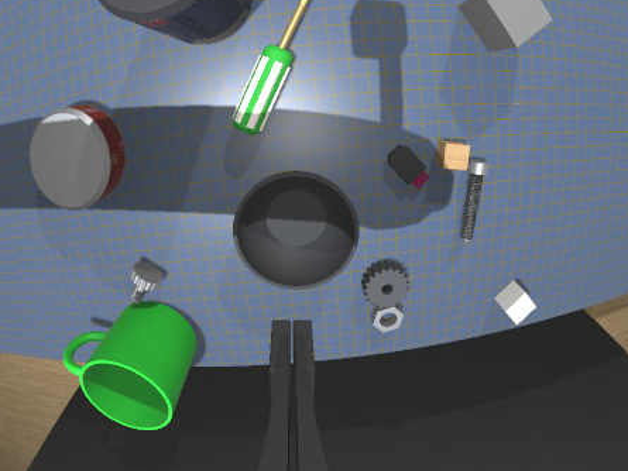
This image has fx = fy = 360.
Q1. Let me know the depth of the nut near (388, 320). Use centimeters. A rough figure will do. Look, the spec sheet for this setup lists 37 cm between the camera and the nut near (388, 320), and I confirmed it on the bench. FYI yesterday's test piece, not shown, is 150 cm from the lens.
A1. 37 cm.

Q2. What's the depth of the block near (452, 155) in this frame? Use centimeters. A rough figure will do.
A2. 29 cm.

